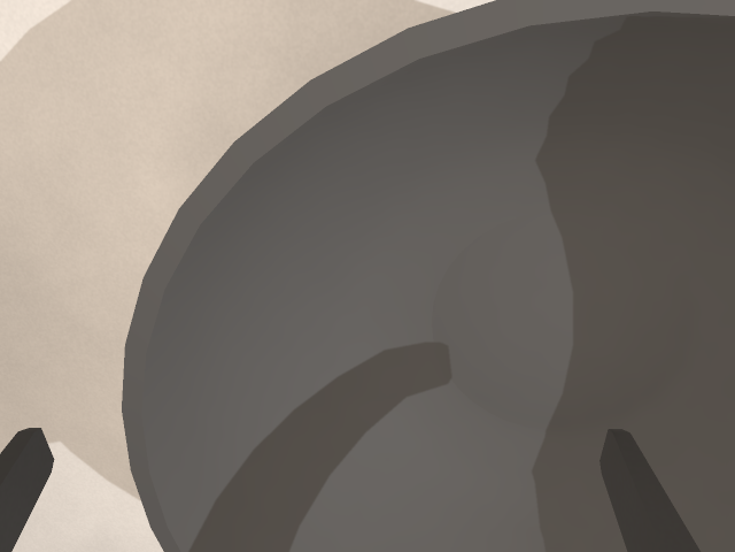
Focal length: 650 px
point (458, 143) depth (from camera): 0.106 meters
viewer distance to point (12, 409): 0.172 meters
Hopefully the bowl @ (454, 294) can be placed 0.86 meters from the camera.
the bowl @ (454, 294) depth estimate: 0.128 meters
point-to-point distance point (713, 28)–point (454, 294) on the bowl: 0.069 meters
